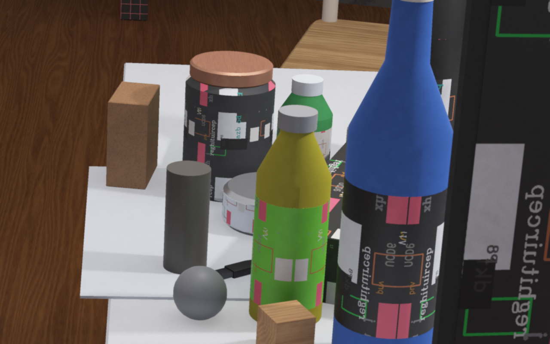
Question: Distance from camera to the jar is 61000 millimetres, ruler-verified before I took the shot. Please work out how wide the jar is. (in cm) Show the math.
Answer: 61000 millimetres can't be right, so I'll go by the picture.
Distance from the camera ≈ 146.7 cm
Endpoints: (184, 125), (273, 128)
Size in the image = √((273 - 184)² + (128 - 125)²) = 89 px
Focal length ≈ 1560 px
Real size = distance from the camera × size in the image / focal length = 146.7 × 89 / 1560 = 8.4 cm
